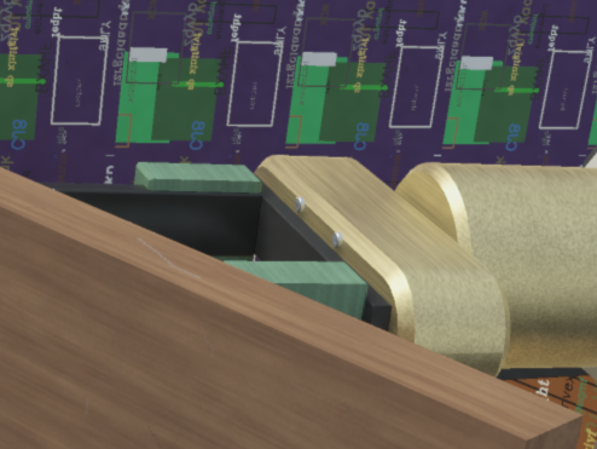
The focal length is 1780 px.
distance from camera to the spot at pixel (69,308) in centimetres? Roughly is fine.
41
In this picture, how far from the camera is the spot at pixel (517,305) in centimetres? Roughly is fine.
57
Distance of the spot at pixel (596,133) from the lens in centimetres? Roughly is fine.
88
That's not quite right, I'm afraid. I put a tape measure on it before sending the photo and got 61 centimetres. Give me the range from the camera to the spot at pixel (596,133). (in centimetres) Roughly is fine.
61
